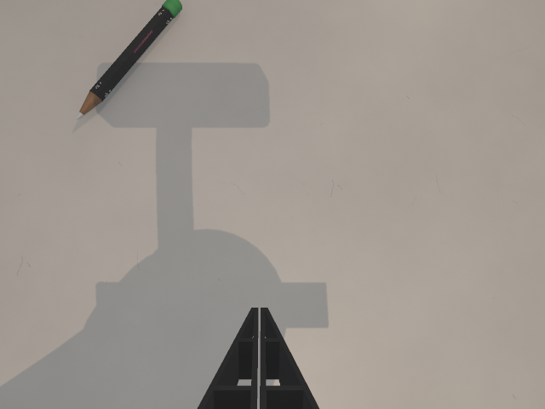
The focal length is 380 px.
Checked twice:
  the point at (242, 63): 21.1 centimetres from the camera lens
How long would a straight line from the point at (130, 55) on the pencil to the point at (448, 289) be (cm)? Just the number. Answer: 20.1
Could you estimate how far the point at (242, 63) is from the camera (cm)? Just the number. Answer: 21.1
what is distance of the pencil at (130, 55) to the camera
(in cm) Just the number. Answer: 20.1
